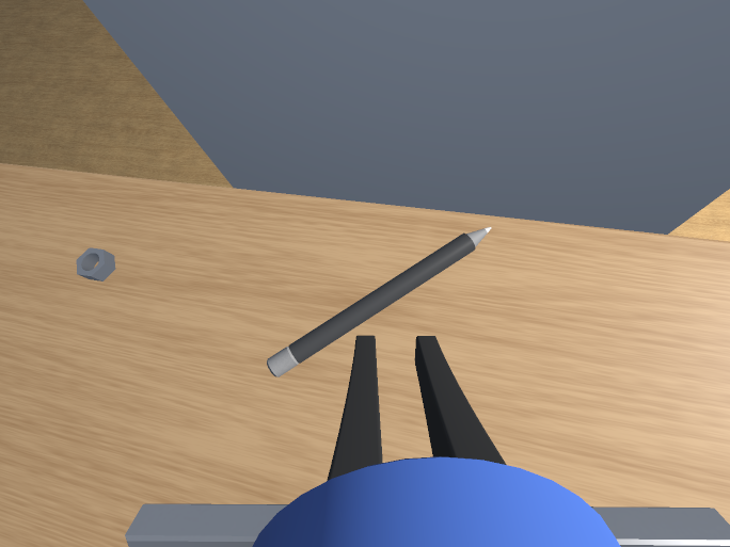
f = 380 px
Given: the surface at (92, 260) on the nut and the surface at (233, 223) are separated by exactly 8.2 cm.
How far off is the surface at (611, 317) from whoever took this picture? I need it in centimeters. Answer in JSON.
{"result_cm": 16.7}

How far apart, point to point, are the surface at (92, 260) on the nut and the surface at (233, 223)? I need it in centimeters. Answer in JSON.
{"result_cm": 8.2}

